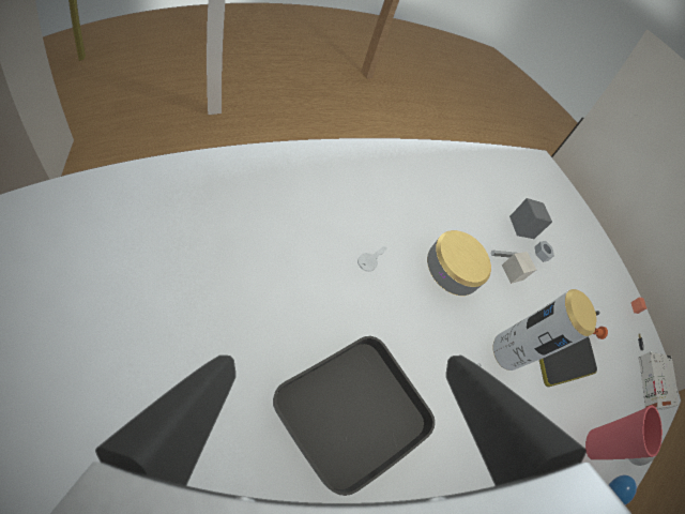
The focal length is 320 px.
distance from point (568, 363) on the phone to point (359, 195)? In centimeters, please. Approximately 40.1 centimetres.
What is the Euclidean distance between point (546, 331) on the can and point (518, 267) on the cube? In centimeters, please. 15.4 centimetres
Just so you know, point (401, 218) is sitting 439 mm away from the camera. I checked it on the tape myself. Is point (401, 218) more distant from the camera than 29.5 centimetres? Yes.
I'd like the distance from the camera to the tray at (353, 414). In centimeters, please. 28.3 centimetres.
